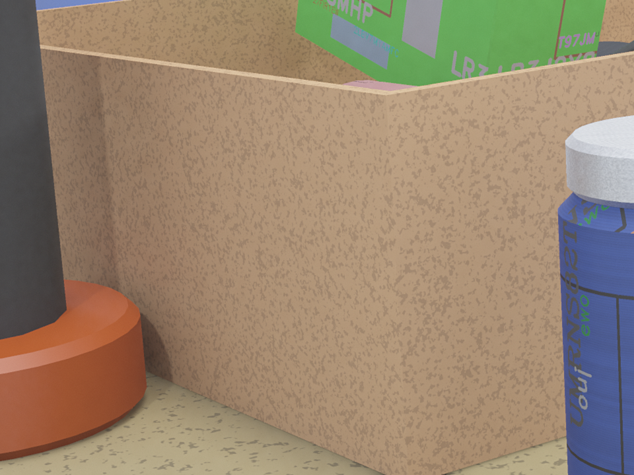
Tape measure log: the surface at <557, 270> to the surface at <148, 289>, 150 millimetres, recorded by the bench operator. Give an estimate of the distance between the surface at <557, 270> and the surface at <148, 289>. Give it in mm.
150 millimetres

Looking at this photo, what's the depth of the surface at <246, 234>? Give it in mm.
roughly 519 millimetres

